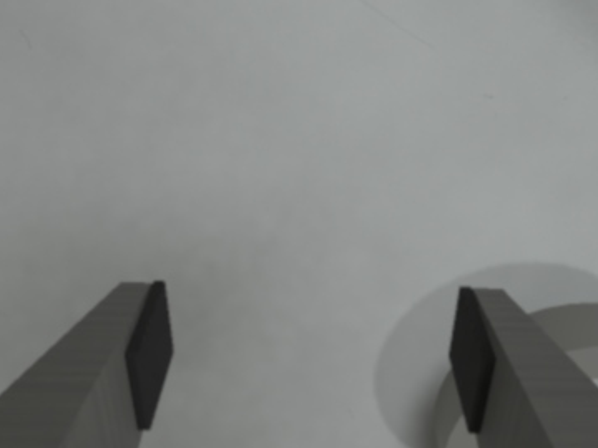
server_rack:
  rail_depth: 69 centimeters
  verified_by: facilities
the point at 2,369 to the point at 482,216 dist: 18.6 centimeters.
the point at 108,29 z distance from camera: 18.3 centimeters.
